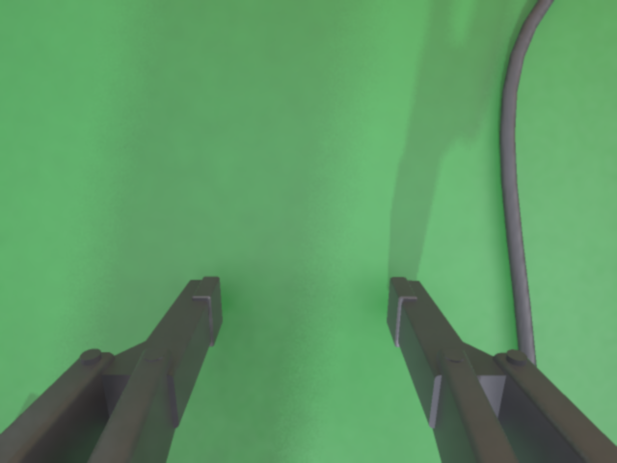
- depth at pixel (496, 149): 0.162 m.
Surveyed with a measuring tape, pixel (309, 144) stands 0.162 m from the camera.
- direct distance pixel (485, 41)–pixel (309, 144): 0.084 m.
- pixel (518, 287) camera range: 0.15 m.
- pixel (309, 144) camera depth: 0.162 m.
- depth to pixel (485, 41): 0.167 m.
